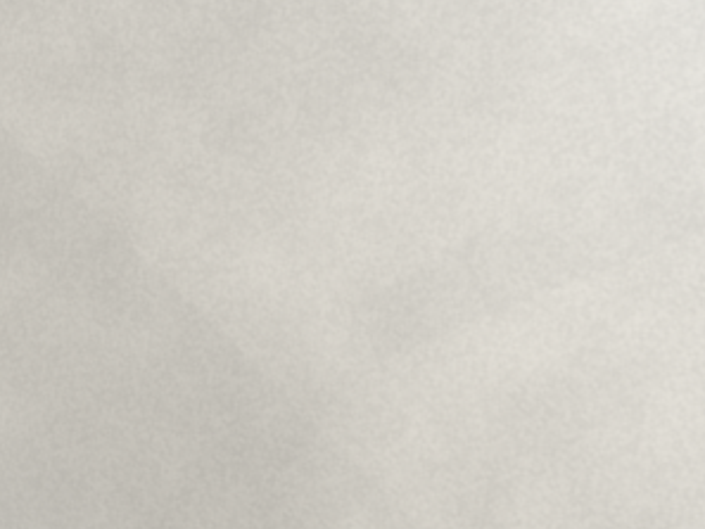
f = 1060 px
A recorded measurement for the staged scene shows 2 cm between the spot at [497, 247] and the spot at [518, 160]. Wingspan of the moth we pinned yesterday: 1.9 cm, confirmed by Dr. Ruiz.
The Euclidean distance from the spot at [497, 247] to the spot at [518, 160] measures 2 cm.
